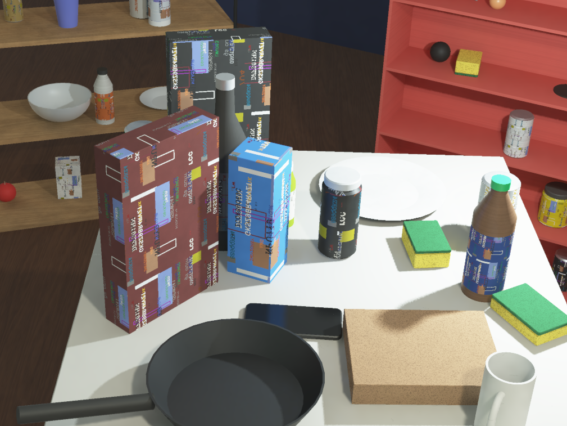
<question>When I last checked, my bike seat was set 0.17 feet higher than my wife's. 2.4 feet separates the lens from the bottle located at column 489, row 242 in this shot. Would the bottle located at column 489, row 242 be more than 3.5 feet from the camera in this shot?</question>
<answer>no</answer>
